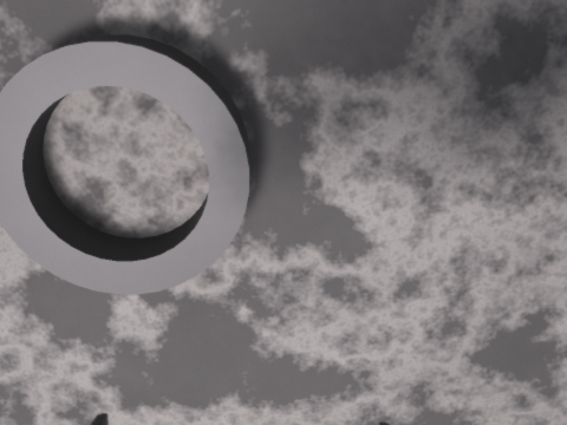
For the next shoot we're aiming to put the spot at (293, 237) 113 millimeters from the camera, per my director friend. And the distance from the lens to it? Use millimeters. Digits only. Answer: 279
